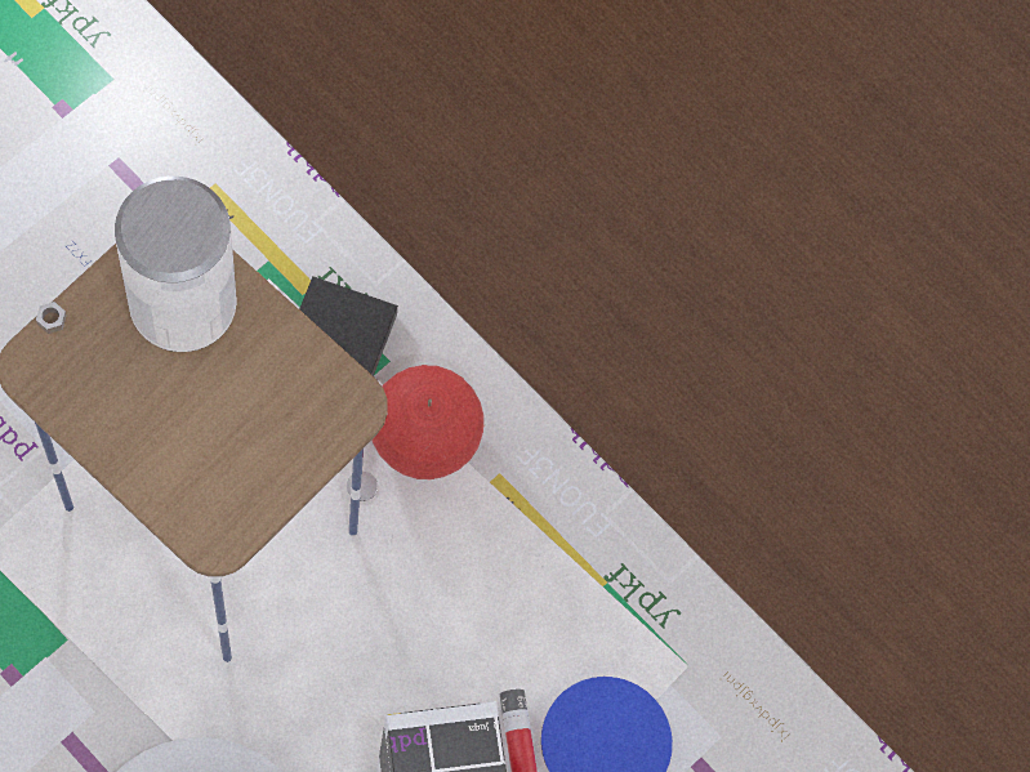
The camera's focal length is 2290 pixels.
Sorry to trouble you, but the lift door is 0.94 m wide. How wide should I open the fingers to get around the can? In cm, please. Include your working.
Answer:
Depth: about 130.9 cm
Endpoints: (121, 268), (232, 259)
Size in the image = sqrt((232 - 121)^2 + (268 - 259)^2) = 111 px
Physical size = depth * size in the image / focal length = 130.9 * 111 / 2290 = 6.3 cm
